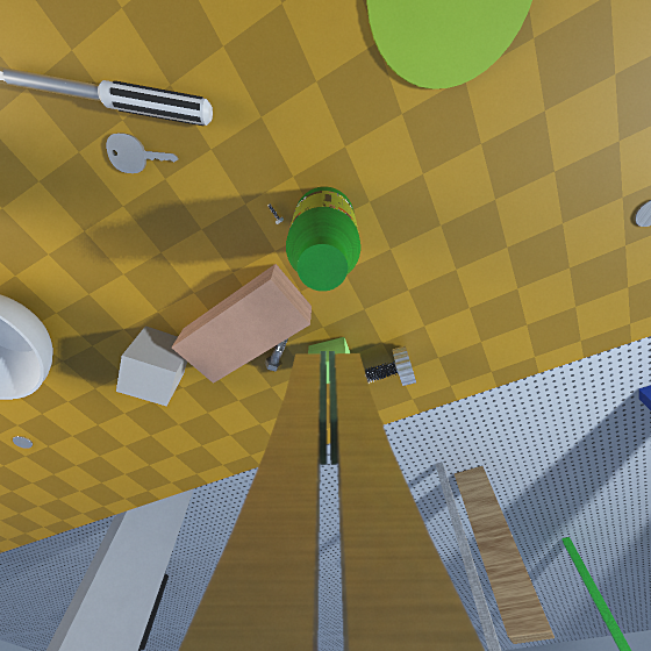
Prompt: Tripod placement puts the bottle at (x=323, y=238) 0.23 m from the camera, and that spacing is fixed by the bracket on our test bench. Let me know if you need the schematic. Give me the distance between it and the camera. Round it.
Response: The answer is 0.23 m.

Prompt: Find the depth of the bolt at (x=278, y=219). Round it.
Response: The camera is 0.32 m from the bolt at (x=278, y=219).

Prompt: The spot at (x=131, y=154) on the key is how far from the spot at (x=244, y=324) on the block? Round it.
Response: 0.18 m

